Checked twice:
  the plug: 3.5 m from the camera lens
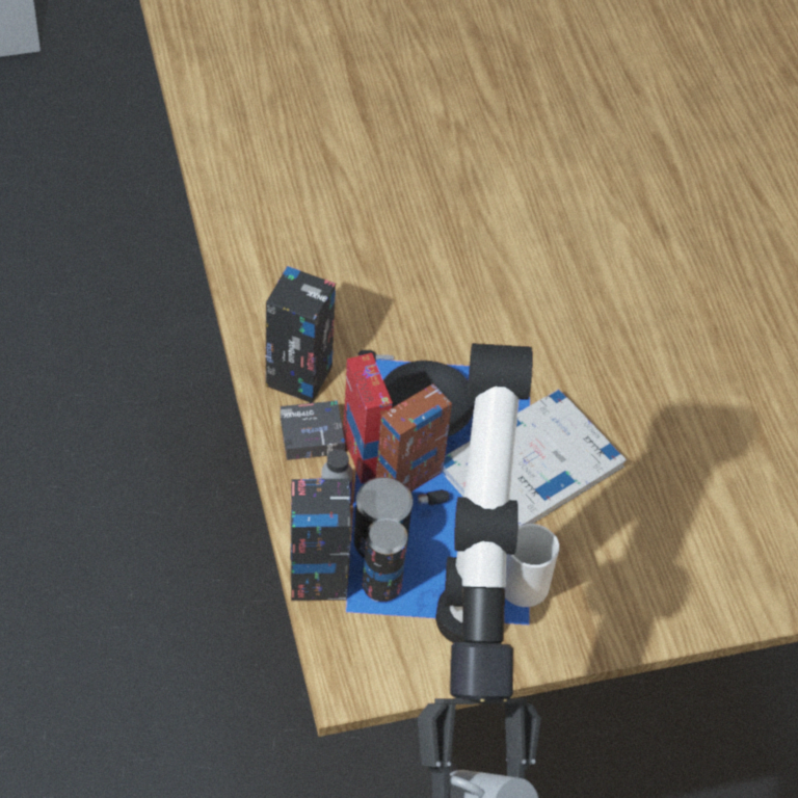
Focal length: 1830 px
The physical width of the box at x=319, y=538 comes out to 0.1 m.
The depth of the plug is 3.5 m.
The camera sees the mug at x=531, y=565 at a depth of 3.28 m.
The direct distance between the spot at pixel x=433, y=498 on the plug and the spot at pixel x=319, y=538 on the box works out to 0.36 m.
